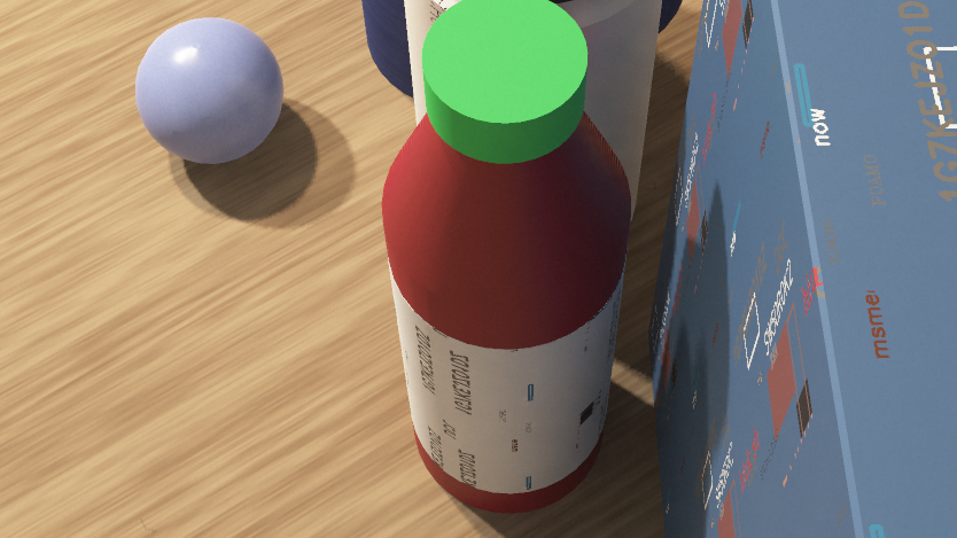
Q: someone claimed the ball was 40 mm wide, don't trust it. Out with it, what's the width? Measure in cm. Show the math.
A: Distance from the camera ≈ 42.7 cm
Endpoints: (140, 113), (279, 67)
Size in the image = √((279 - 140)² + (113 - 67)²) = 146 px
Focal length ≈ 1450 px
Real size = distance from the camera · size in the image / focal length = 42.7 · 146 / 1450 = 4.3 cm
